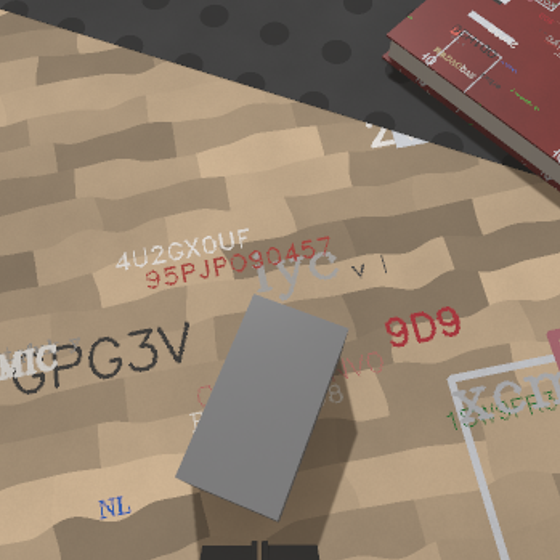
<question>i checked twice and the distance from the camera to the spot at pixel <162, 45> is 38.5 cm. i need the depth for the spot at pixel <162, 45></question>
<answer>38.5 cm</answer>
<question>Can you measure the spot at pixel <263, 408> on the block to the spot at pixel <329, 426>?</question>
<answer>5.5 cm</answer>
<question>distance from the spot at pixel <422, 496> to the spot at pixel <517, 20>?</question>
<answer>25.8 cm</answer>
